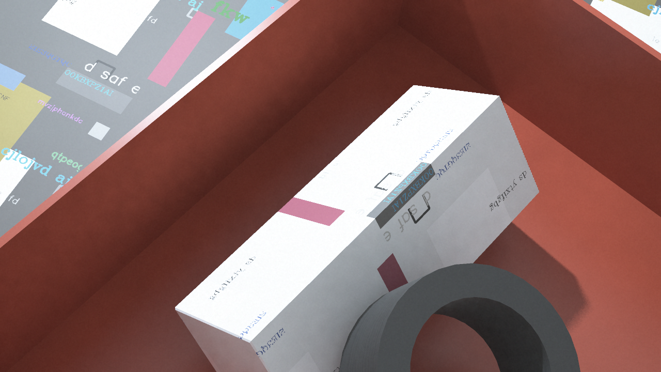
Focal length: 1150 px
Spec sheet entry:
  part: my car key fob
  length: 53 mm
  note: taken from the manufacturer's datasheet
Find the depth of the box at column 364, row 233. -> 577 mm.
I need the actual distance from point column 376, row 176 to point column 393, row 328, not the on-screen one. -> 105 mm.
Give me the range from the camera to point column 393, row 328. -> 535 mm.
